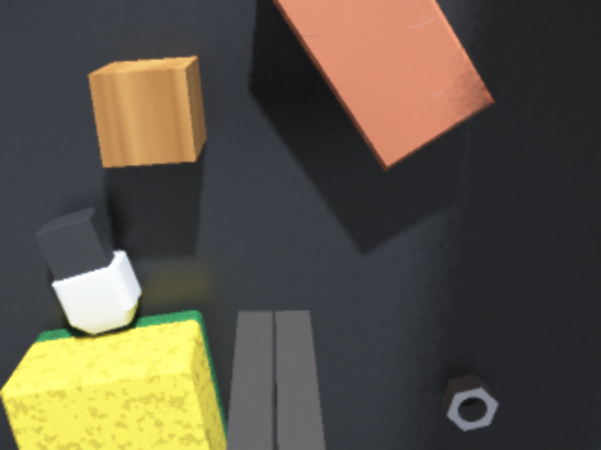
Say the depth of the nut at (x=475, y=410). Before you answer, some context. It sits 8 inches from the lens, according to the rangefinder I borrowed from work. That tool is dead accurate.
8 inches
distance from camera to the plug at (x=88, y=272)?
approx. 7 inches
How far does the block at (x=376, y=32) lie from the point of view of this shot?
approx. 6 inches
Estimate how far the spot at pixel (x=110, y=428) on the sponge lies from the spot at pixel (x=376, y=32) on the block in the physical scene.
approx. 5 inches
